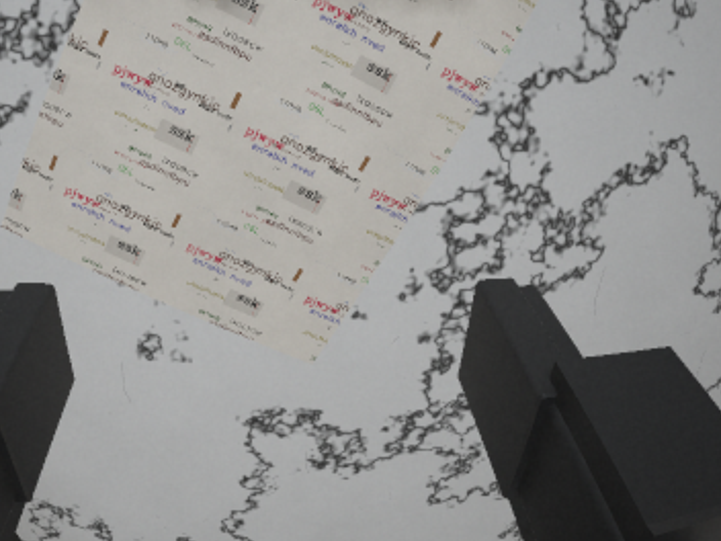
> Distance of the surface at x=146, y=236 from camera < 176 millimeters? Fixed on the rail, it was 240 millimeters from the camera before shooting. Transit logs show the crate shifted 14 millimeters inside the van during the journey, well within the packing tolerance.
no
